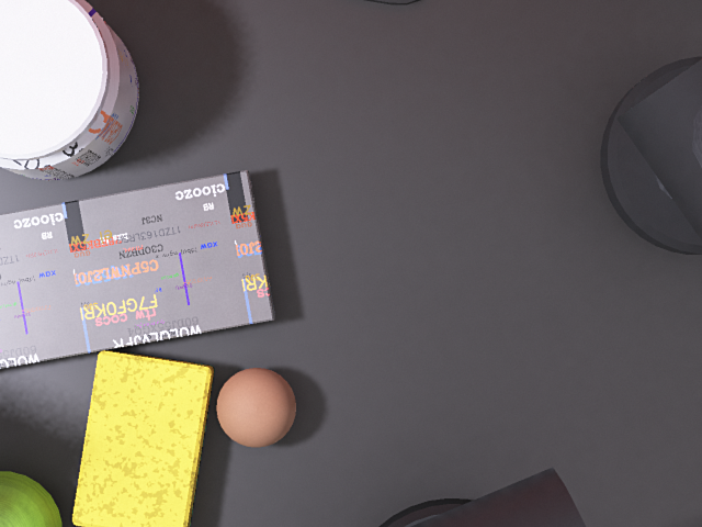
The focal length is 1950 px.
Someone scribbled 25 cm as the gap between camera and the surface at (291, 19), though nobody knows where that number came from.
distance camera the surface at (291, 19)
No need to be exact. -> 100 cm.
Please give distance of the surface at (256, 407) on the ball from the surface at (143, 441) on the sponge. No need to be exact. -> 6 cm.
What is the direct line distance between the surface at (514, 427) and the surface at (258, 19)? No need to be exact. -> 25 cm.
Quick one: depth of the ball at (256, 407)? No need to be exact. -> 96 cm.
